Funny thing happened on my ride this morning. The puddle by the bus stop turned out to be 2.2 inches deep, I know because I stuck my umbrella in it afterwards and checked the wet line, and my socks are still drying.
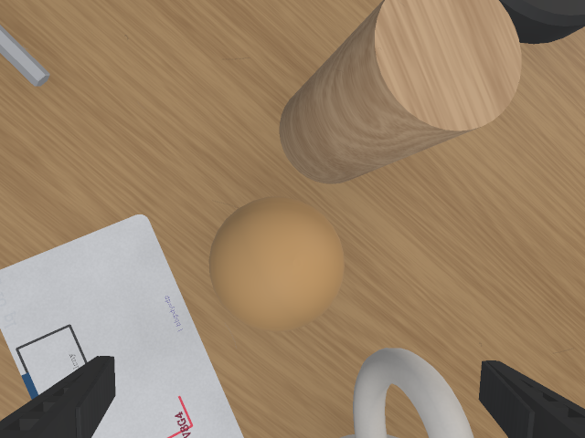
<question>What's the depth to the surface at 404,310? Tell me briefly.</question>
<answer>8 inches, roughly.</answer>
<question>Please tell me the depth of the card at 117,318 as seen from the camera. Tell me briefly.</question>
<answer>Around 6.8 inches.</answer>
